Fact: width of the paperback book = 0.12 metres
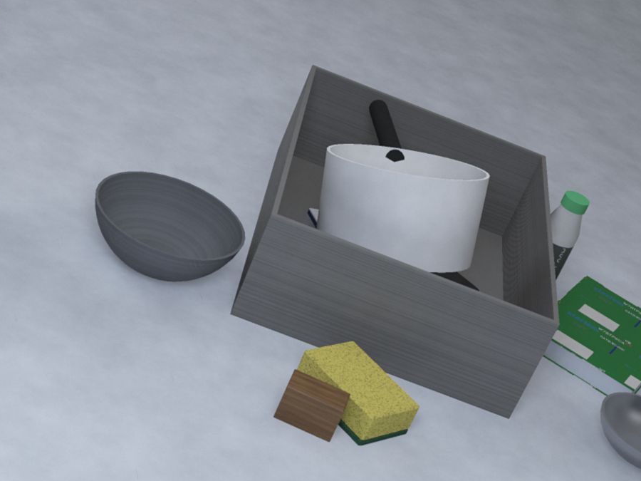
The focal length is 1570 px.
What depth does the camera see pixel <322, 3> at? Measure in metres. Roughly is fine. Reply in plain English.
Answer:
Its depth is about 2.4 metres.
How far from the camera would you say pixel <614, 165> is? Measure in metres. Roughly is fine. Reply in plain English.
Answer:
2.3 metres from the camera.
